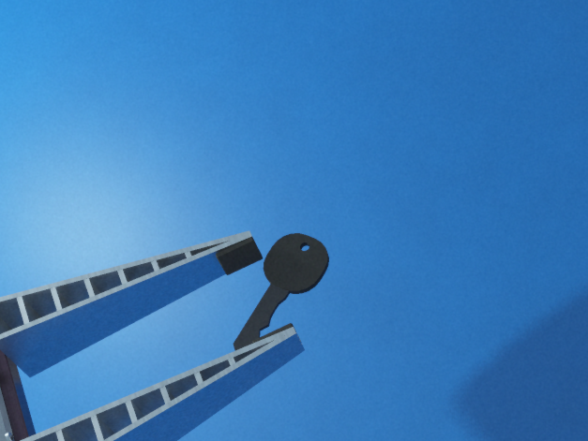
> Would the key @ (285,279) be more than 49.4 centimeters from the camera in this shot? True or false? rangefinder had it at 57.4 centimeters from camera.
True
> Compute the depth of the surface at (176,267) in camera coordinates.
57.8 centimeters
